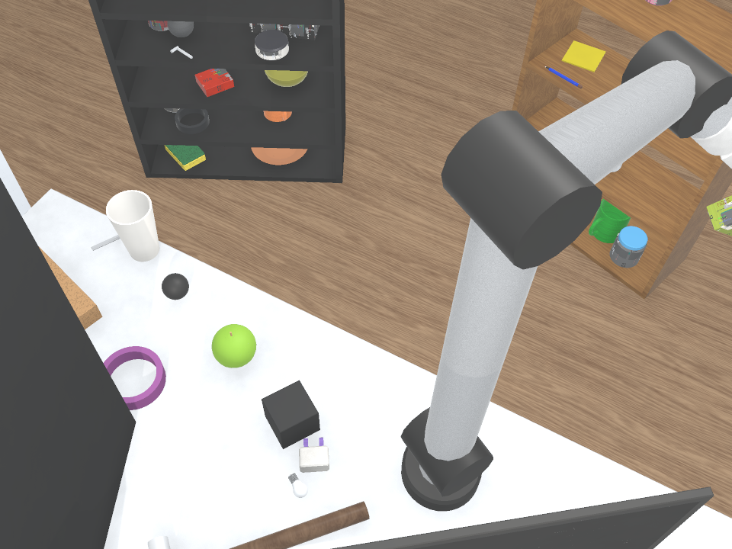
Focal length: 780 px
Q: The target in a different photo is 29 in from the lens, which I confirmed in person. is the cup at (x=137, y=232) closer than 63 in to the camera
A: yes
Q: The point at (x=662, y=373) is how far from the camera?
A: 77 in
